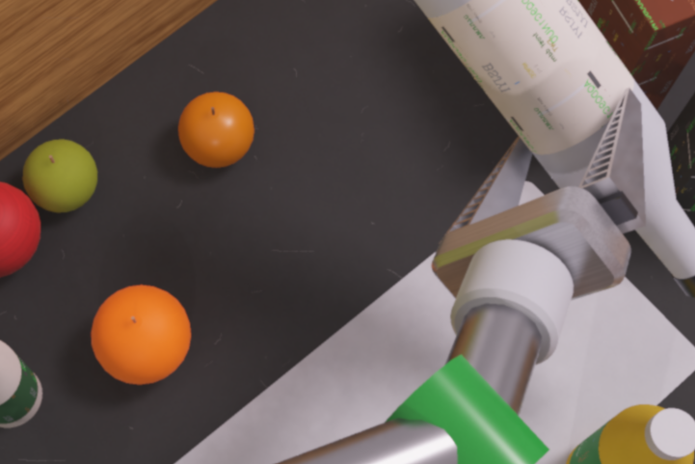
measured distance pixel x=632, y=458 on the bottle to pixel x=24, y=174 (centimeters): 51.8
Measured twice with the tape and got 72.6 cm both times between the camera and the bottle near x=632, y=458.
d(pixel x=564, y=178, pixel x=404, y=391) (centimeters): 26.9
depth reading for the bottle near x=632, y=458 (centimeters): 72.6
